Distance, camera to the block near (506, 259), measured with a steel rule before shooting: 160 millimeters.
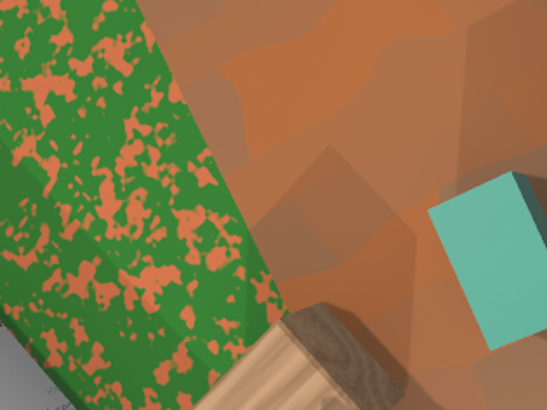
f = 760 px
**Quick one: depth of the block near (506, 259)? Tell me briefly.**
It's 160 millimeters away.

